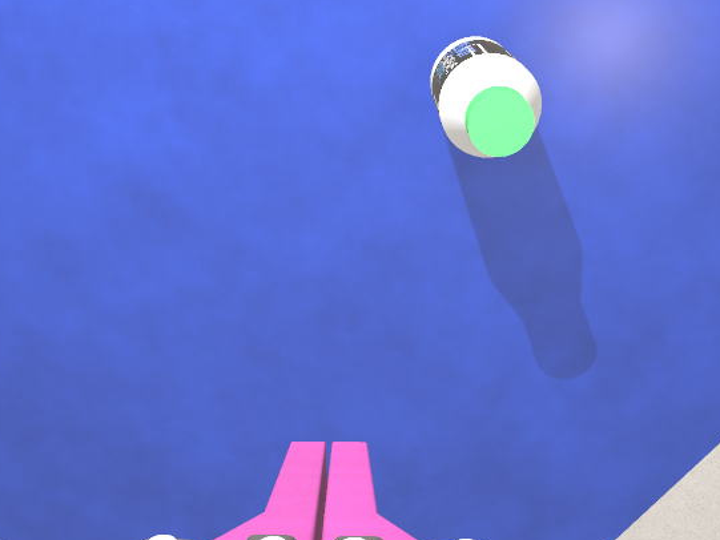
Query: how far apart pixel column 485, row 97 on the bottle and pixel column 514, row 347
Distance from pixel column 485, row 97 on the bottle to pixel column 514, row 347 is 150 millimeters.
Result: 150 millimeters
